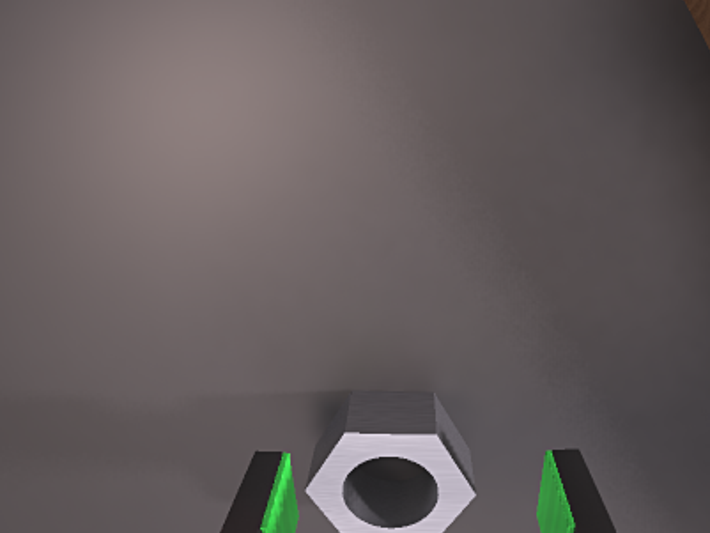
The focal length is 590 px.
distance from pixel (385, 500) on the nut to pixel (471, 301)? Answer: 63 millimetres
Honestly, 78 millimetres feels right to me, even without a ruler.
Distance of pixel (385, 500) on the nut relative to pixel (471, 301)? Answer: 63 millimetres
